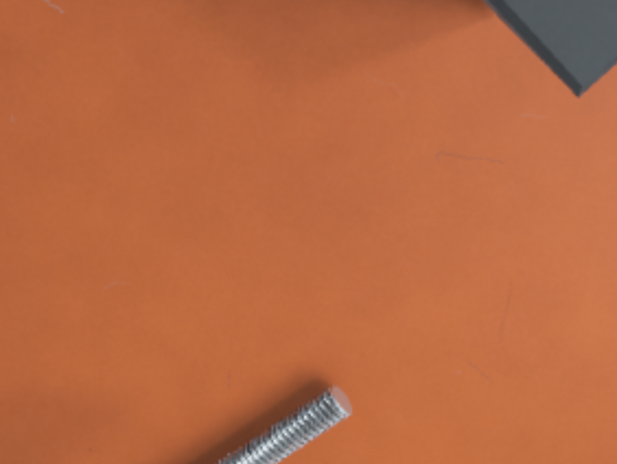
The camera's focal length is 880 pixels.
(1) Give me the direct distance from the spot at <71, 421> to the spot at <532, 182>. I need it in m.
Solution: 0.118
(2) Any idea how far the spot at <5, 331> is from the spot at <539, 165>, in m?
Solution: 0.121
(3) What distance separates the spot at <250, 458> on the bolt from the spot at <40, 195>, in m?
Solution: 0.074
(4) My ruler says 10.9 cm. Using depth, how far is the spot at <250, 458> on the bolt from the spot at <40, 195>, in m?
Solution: 0.109
